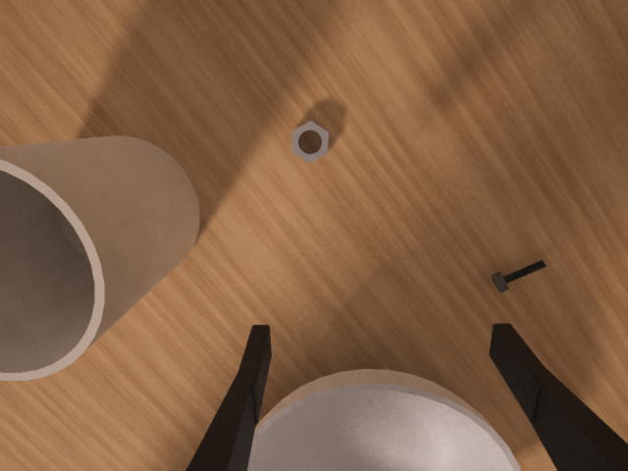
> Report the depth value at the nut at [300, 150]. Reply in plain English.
It's 19 centimeters away.
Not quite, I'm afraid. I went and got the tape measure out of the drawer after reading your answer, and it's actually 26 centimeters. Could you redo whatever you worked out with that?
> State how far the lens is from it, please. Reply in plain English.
You said it's 26 centimeters.
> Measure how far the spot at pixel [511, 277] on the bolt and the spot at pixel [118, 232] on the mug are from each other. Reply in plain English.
Straight line: 23.4 centimeters.
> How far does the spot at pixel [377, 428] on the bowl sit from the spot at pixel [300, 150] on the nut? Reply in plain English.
I get 21.2 centimeters.
